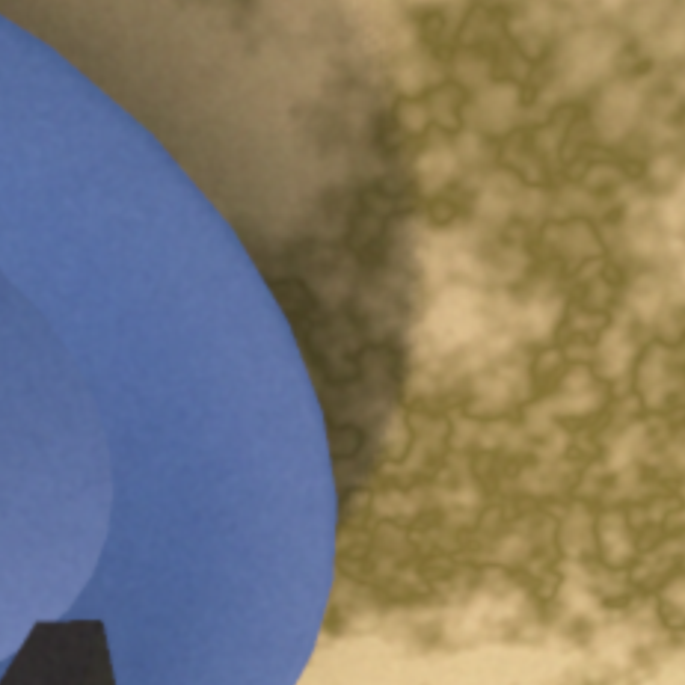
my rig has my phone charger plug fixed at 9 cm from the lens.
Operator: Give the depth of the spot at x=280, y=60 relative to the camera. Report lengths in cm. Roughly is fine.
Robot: 22 cm.
